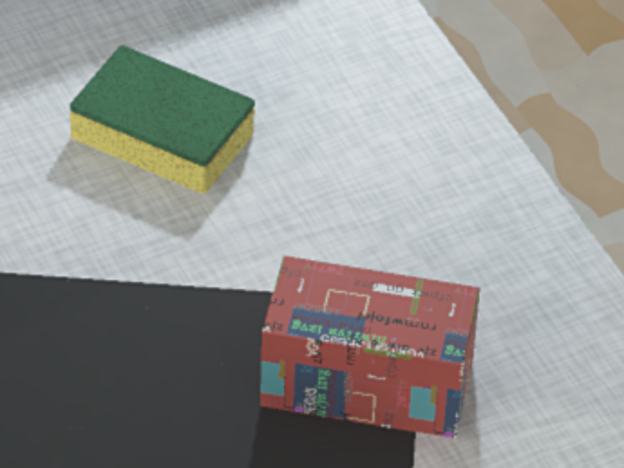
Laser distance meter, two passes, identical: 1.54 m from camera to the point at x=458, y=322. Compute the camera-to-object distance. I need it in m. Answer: 1.54 m
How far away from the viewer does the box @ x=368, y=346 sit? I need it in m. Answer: 1.53 m
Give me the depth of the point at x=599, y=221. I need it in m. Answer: 2.53 m
